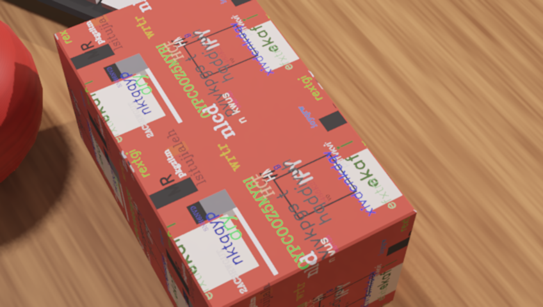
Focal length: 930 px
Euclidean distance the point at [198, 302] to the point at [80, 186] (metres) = 0.114
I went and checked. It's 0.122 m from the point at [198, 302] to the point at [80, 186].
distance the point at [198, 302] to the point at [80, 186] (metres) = 0.122
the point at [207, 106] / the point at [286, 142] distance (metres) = 0.035
